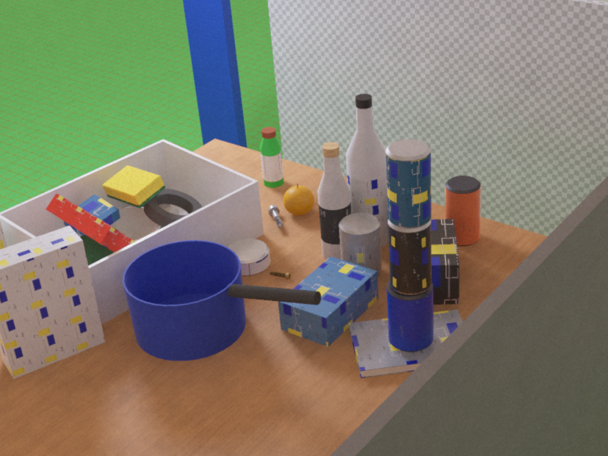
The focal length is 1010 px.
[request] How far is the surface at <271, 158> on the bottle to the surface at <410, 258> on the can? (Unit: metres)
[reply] 0.67 metres
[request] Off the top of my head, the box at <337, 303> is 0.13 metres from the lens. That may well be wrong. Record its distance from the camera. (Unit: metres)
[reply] 1.7 metres
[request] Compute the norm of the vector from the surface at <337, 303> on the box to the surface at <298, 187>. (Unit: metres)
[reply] 0.42 metres
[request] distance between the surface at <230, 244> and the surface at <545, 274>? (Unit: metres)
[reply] 0.87 metres
